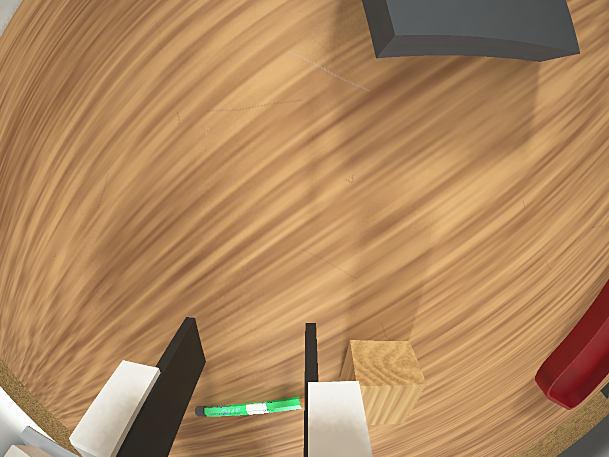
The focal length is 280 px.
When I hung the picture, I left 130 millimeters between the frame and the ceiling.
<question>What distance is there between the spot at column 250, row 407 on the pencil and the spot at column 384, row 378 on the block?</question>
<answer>93 millimeters.</answer>
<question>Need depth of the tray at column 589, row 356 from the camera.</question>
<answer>145 millimeters.</answer>
